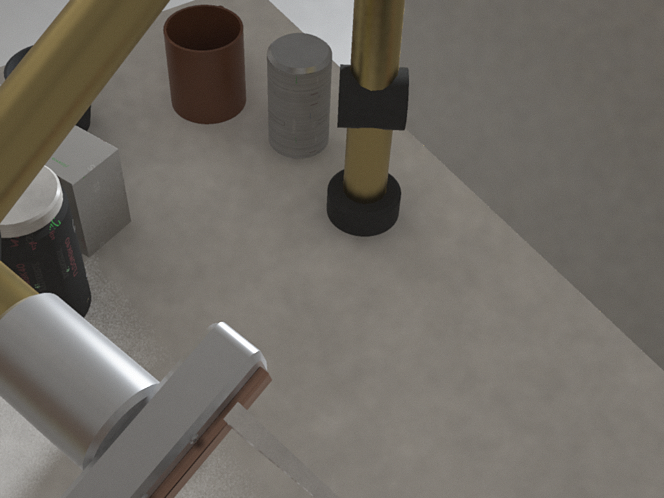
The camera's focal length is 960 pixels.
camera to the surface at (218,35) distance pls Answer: Approximately 43 inches.
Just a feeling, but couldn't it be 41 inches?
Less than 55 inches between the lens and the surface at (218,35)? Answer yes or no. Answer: Yes.
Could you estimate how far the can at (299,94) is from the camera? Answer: Approximately 38 inches.
